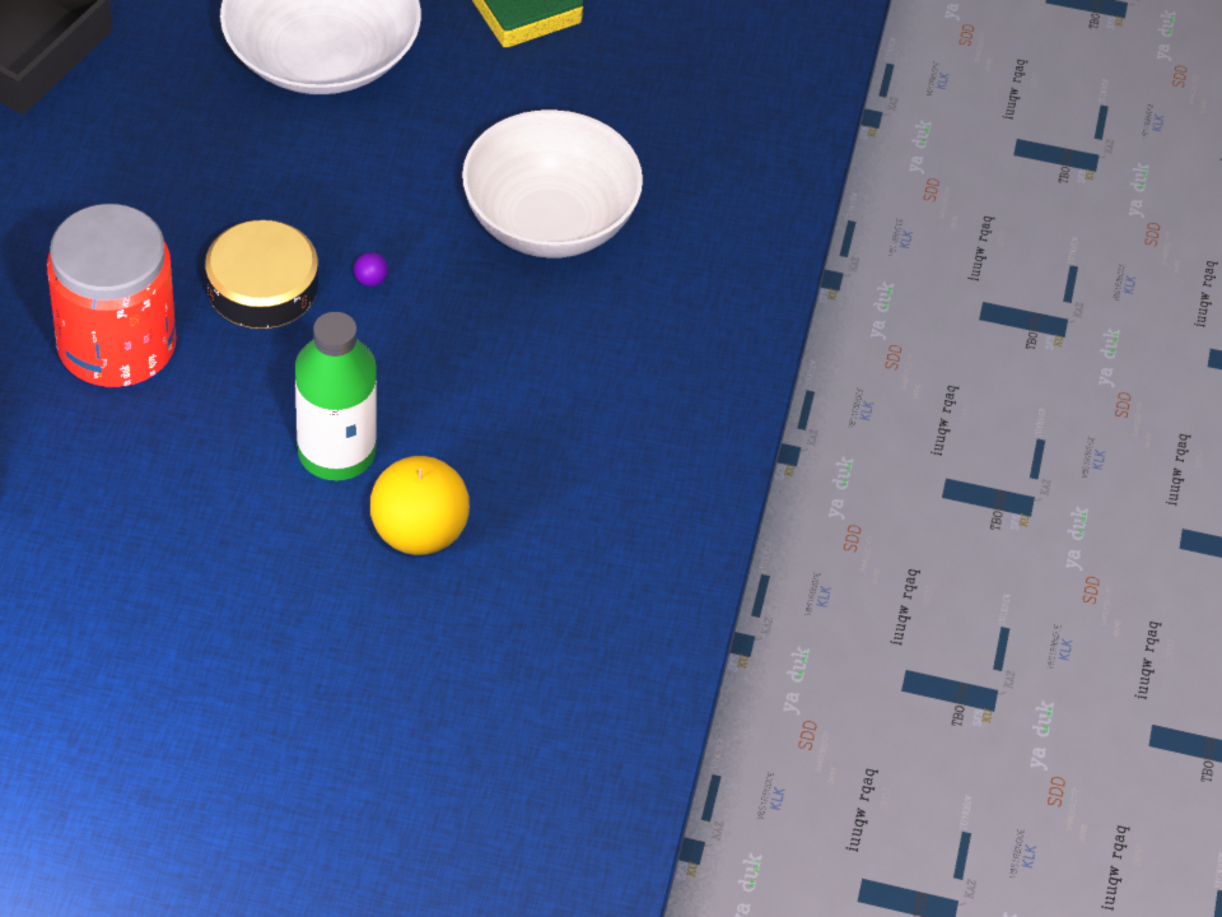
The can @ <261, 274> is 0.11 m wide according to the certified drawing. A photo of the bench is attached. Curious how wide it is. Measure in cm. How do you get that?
Actual span = 11.0 cm (given)
No estimate is needed, so the answer is 11.0 cm.
